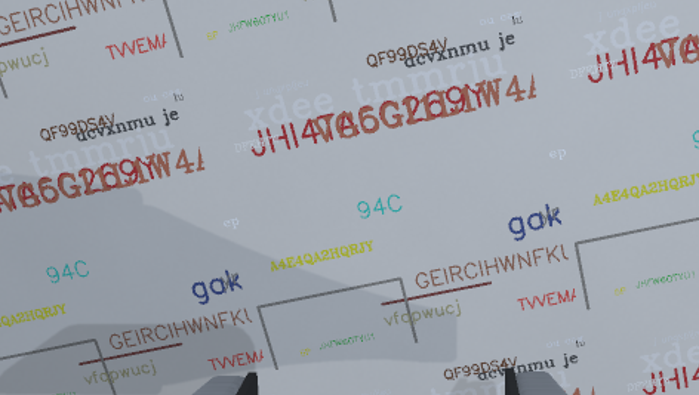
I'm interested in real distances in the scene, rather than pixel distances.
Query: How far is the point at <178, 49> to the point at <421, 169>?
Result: about 0.05 m
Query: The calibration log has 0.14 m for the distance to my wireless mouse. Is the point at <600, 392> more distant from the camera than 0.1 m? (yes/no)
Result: yes
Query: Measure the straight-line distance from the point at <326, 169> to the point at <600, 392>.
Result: about 0.07 m
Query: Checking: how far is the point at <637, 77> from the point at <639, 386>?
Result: about 0.06 m
